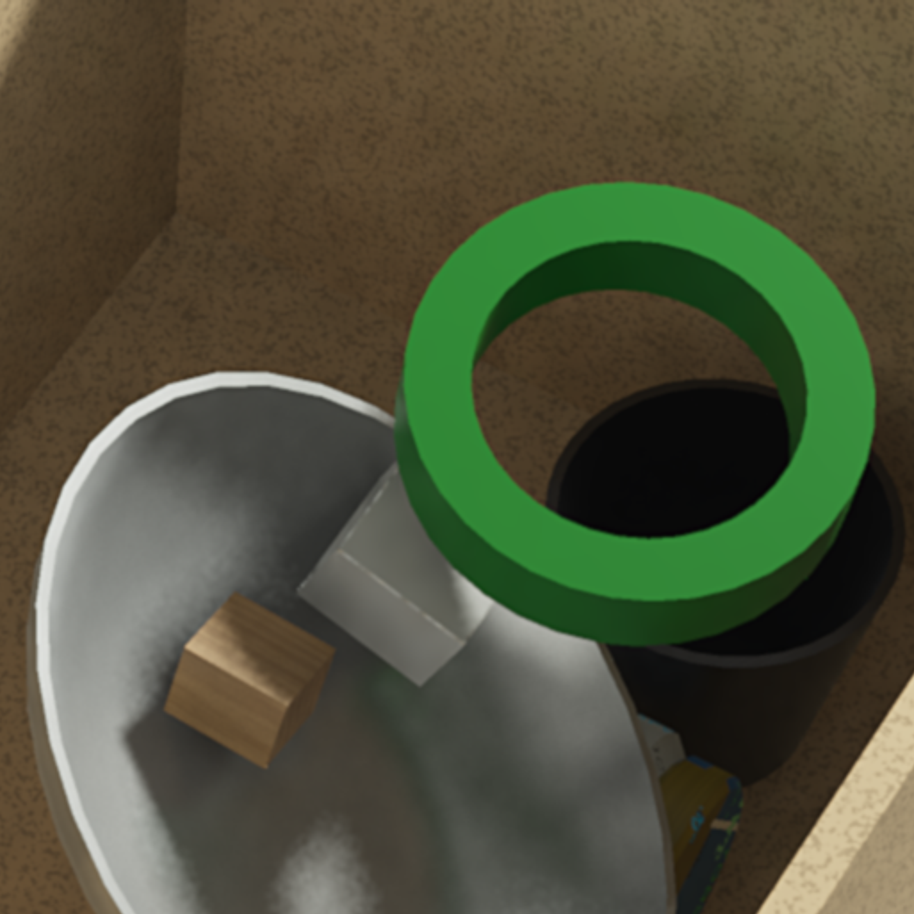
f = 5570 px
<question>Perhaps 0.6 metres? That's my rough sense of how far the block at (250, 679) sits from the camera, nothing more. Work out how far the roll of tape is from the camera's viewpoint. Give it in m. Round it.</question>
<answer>1.3 metres</answer>
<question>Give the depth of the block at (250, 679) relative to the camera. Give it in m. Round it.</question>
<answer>1.3 metres</answer>
